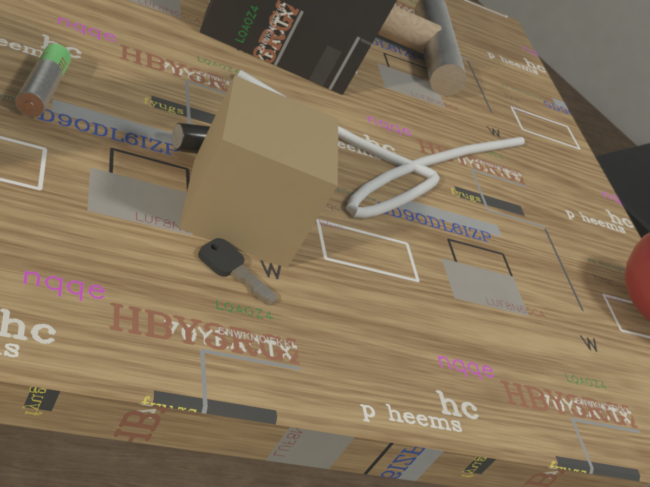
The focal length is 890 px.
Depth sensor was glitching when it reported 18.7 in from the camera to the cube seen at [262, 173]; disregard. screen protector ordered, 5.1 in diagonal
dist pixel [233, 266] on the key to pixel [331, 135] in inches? 3.2 in
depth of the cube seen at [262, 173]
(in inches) 16 in
